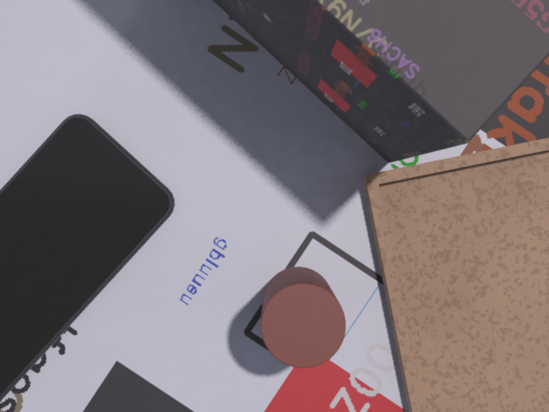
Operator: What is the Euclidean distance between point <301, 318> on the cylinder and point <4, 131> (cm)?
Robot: 20.5 centimetres
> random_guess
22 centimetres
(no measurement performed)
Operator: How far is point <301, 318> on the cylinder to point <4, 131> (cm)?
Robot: 20.5 centimetres
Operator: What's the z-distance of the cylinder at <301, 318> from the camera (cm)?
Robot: 40.7 centimetres
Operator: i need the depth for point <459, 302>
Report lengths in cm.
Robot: 49.3 centimetres
